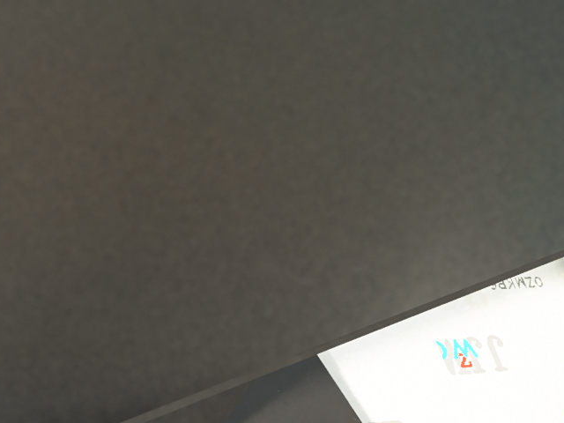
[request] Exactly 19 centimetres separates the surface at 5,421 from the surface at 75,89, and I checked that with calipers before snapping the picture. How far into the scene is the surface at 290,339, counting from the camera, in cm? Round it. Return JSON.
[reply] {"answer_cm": 62}
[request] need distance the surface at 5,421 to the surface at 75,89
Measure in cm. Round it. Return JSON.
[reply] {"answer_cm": 19}
